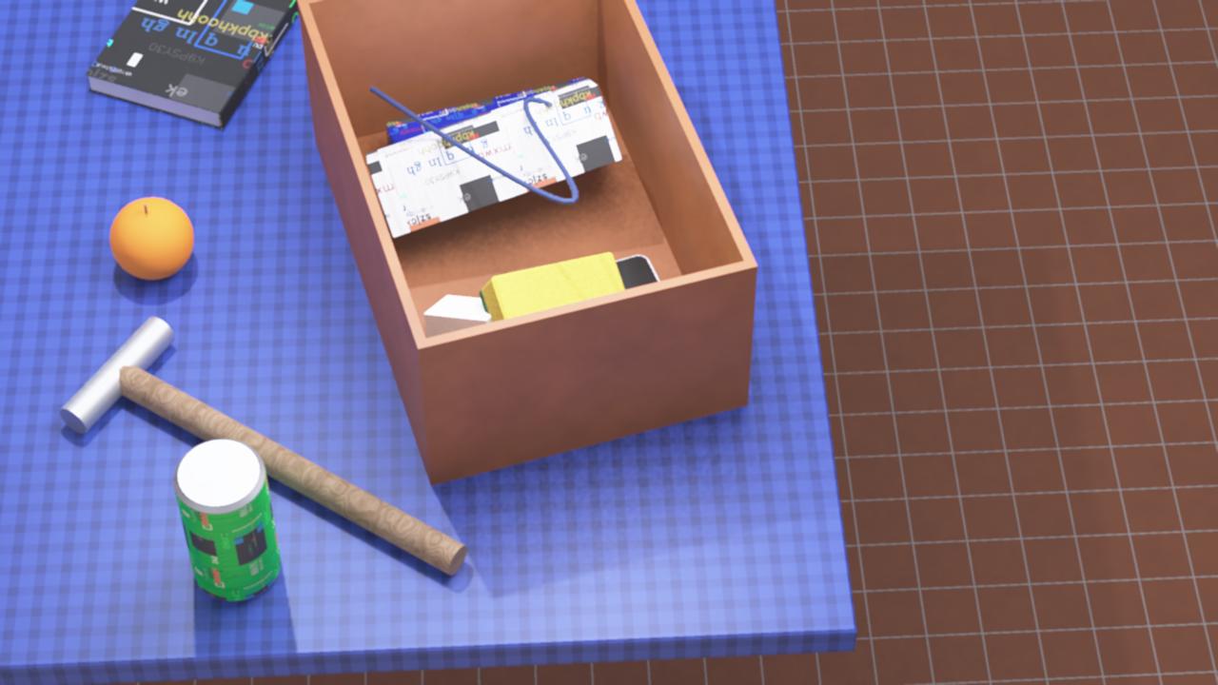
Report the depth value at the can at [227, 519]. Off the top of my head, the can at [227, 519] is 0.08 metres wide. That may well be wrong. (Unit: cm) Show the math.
Real size ~ 6.4 cm
Opposite edges: (184, 529), (271, 510)
Apparent size = sqrt((271 - 184)**2 + (529 - 510)**2) = 89 px
Focal length ~ 2590 px
Depth = focal length * real size / apparent size = 2590 * 6.4 / 89 = 186.2 cm
